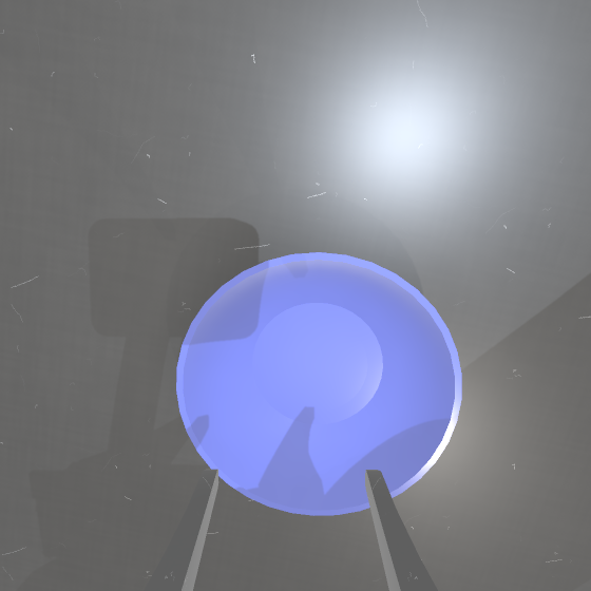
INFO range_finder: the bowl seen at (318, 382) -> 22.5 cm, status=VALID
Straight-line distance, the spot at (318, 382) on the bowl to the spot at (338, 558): 11.5 cm.
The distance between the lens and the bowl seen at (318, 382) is 22.5 cm.
